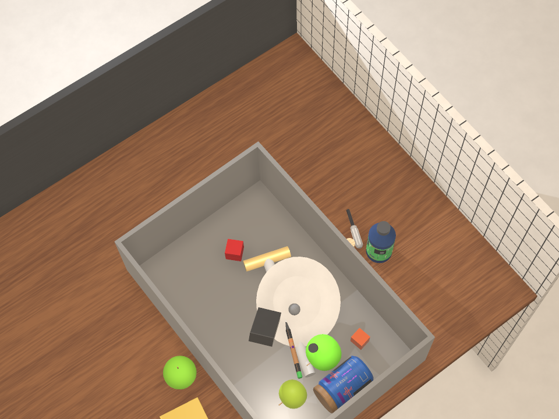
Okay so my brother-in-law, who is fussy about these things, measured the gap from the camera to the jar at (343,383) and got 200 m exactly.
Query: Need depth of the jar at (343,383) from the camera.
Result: It looks closer to 204 cm, so I'd double-check that 200 m.
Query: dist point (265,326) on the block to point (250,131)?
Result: Approx. 57 cm
